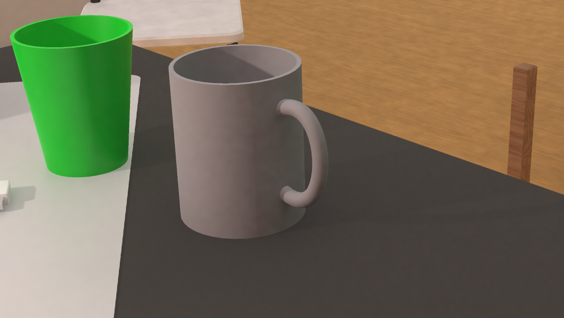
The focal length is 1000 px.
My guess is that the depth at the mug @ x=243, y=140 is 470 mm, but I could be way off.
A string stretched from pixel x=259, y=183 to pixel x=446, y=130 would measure 2499 mm.
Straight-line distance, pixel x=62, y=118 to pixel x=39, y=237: 102 mm.
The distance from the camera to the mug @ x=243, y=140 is 615 mm.
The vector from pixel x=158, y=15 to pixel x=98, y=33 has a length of 1930 mm.
